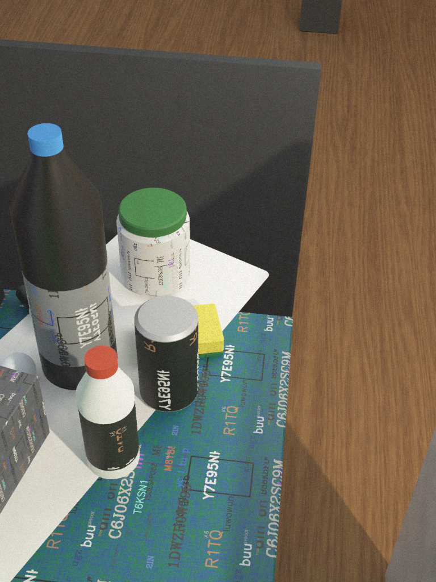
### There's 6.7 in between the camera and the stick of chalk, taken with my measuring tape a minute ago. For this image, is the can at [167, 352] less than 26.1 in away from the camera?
no

